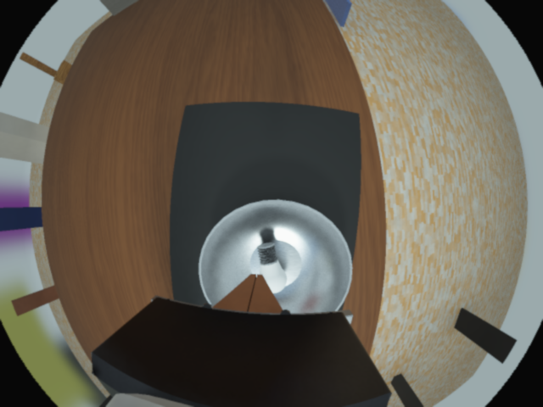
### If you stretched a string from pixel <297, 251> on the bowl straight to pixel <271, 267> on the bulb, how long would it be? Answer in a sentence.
In the real scene, pixel <297, 251> on the bowl and pixel <271, 267> on the bulb are separated by 5.3 cm, point to point.

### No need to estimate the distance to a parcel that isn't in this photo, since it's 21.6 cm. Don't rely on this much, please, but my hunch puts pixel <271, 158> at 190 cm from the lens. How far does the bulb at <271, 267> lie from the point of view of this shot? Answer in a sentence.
Measured from the camera, the bulb at <271, 267> is 23.7 cm away.

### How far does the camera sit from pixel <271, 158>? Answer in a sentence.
Along the camera's viewing axis, pixel <271, 158> is 27.5 cm out.

